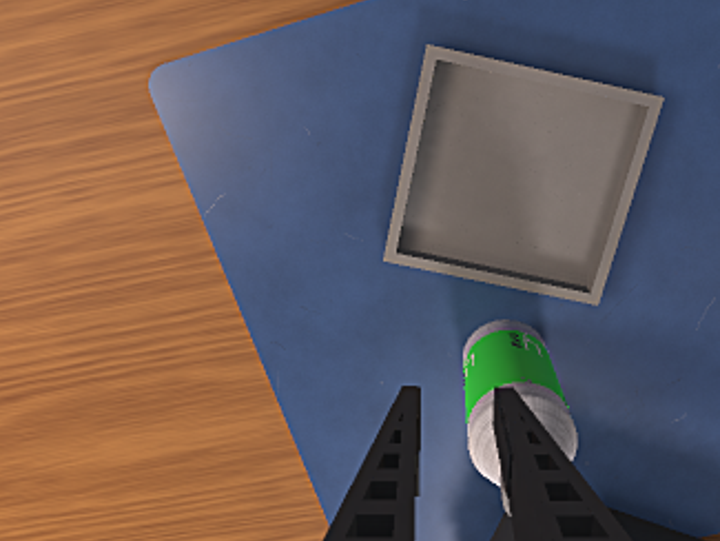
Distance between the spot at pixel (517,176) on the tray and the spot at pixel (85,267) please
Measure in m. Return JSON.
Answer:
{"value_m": 0.292}
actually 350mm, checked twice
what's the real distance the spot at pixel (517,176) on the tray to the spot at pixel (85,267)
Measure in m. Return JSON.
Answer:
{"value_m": 0.35}
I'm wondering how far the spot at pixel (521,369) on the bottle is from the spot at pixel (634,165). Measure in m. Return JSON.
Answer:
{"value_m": 0.165}
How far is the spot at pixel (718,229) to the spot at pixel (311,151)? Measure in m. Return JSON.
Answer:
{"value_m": 0.316}
